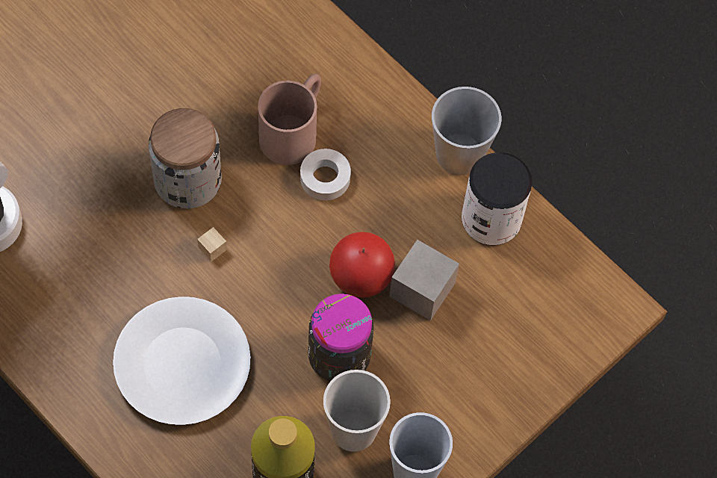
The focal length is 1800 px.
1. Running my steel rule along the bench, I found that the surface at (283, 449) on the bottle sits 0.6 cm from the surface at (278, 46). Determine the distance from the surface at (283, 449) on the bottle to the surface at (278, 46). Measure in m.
Roughly 0.6 meters. The 0.6 cm figure must have the wrong number or unit.
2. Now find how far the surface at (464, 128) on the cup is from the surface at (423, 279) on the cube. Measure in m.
0.24 meters
